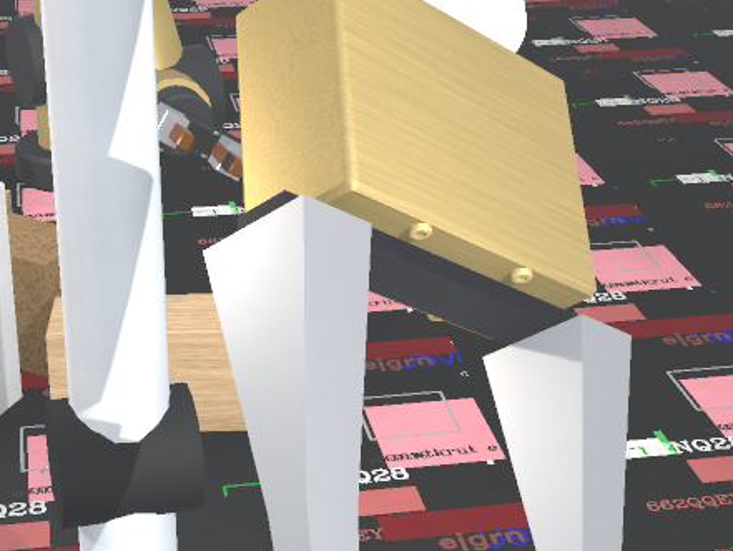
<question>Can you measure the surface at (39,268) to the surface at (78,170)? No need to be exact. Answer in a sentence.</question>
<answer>The segment joining the surface at (39,268) and the surface at (78,170) has a length of 48cm.</answer>
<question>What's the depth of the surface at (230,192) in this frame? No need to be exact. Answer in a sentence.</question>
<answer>The depth at the surface at (230,192) is 155cm.</answer>
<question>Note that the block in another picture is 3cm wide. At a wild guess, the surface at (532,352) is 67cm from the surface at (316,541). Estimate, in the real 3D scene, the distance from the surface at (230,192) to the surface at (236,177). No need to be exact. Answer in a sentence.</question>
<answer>Between the surface at (230,192) and the surface at (236,177), the distance is 28cm.</answer>
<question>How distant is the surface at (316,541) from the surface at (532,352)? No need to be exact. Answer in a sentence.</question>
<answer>The straight-line distance between the surface at (532,352) and the surface at (316,541) is 10cm.</answer>
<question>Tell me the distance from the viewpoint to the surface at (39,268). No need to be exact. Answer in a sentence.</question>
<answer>The depth at the surface at (39,268) is 116cm.</answer>
